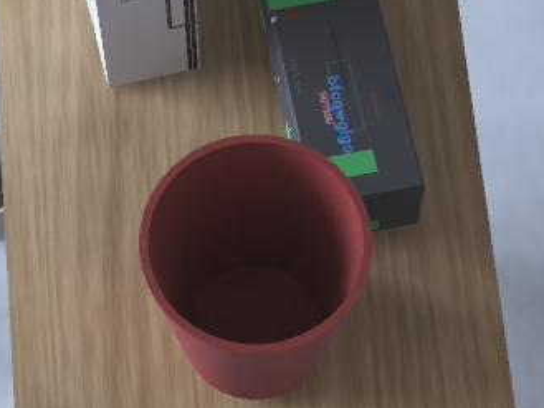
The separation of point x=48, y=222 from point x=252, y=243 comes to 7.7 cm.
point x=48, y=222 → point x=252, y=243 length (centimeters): 7.7
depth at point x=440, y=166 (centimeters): 76.3
